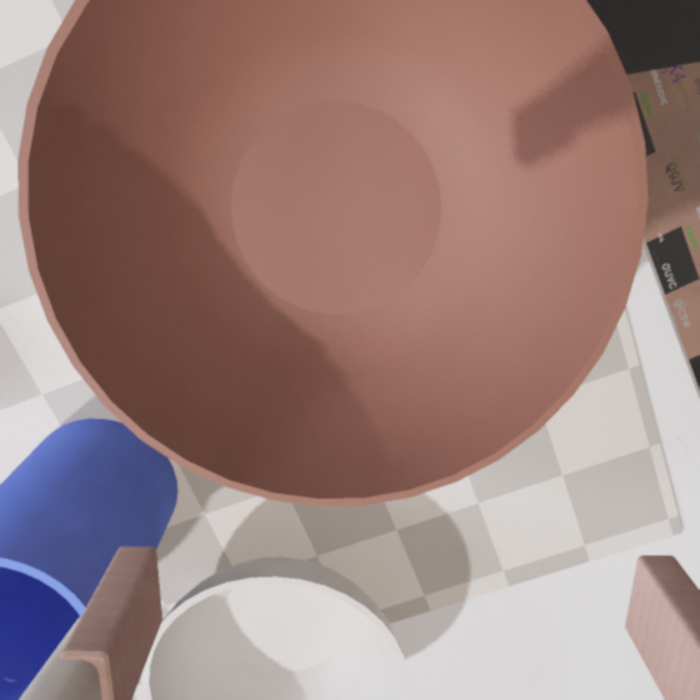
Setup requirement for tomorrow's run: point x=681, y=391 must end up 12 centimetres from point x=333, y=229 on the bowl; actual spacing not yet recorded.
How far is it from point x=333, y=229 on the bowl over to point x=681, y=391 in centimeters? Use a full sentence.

As the crow flies, point x=333, y=229 on the bowl to point x=681, y=391 is 16.3 centimeters.

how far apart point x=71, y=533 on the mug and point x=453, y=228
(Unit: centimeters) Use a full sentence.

Between point x=71, y=533 on the mug and point x=453, y=228, the distance is 17.1 centimeters.

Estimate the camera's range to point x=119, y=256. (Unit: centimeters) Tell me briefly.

The distance between the lens and point x=119, y=256 is 22.8 centimeters.

